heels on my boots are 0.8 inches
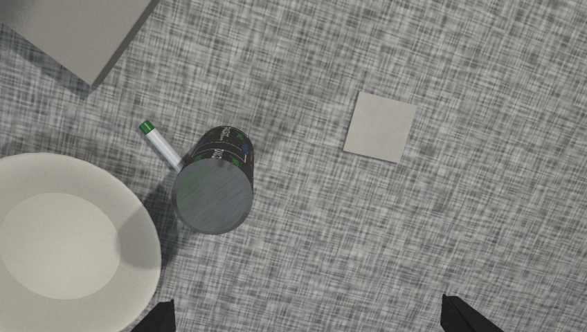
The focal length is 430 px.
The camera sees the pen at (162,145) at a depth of 15.4 inches.
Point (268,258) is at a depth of 17.3 inches.
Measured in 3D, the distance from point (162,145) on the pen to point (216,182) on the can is 5.4 inches.
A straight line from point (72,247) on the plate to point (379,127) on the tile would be 12.4 inches long.
